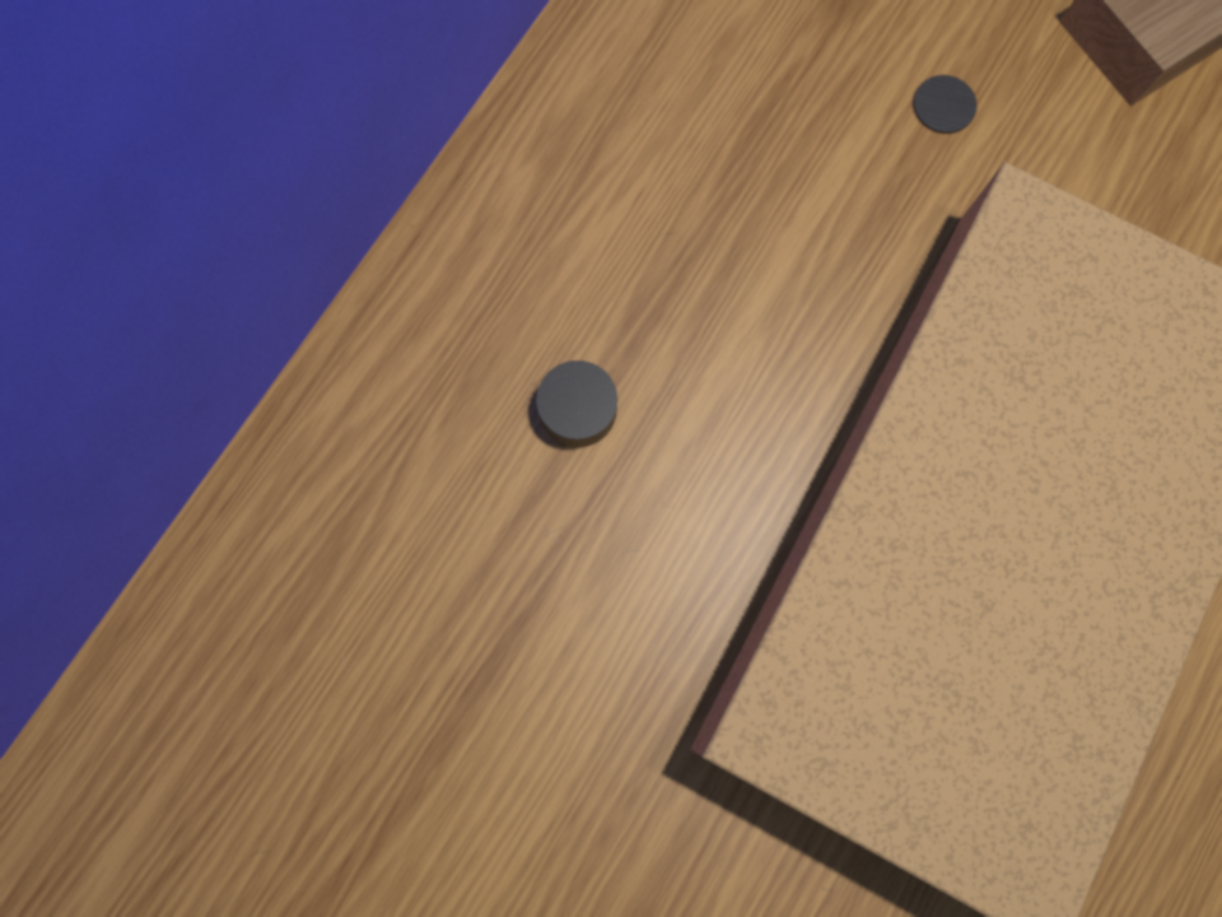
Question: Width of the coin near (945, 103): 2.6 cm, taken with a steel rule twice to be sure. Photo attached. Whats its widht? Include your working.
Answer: Physical size ≈ 2.6 cm (given)
So the width is 2.6 cm.
